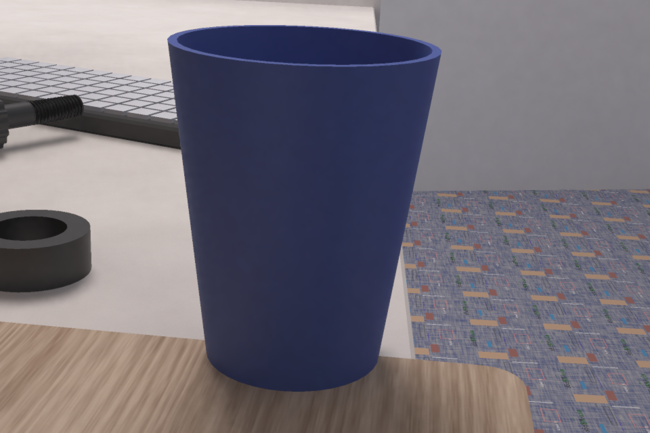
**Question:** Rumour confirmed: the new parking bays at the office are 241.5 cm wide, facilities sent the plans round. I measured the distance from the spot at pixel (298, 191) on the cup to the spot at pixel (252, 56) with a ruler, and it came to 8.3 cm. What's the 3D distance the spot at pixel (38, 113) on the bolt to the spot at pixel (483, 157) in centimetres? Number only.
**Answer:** 337.1

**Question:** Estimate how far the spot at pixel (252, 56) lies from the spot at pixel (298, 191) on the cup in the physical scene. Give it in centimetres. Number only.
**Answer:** 8.3

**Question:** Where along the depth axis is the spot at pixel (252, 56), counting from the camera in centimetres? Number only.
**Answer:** 35.7

